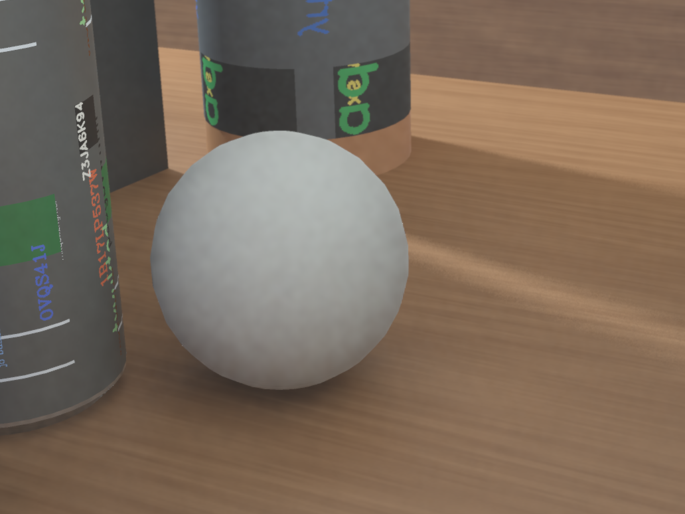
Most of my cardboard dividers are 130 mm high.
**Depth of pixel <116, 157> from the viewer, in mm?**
428

